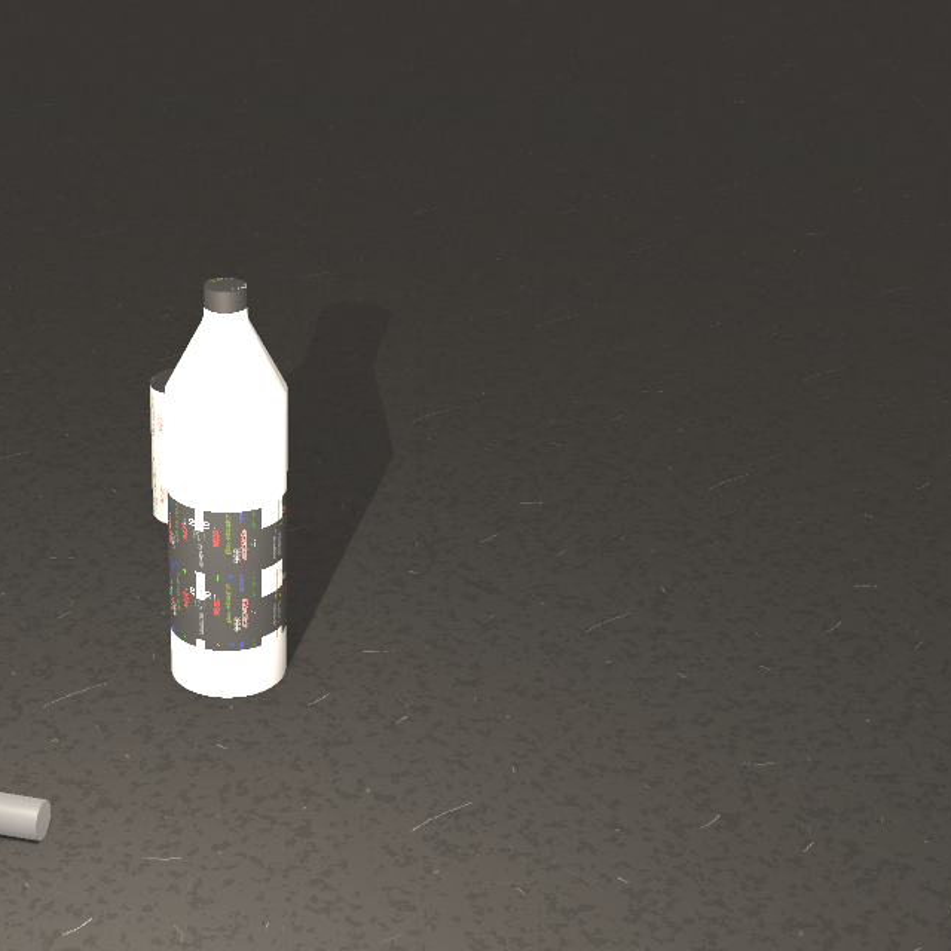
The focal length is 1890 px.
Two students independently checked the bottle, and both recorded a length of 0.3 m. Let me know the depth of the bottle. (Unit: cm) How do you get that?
Real size ≈ 30.0 cm (your figure)
Edge pixels: (226, 278), (226, 696)
Size in the image = 696 - 278 = 418 px
Distance from the camera = focal length * real size / size in the image = 1890 * 30.0 / 418 = 135.6 cm
